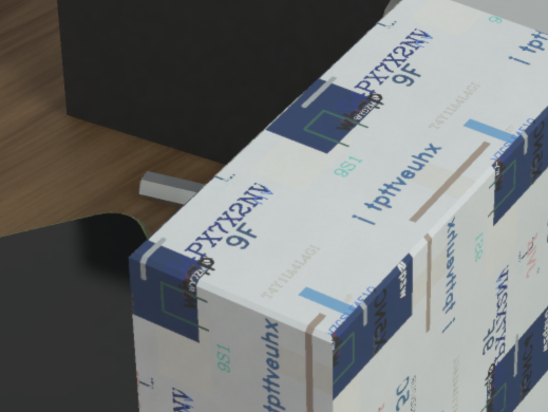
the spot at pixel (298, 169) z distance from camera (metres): 0.46
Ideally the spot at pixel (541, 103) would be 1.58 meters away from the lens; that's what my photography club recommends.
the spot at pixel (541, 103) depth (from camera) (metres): 0.48
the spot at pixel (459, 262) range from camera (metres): 0.46
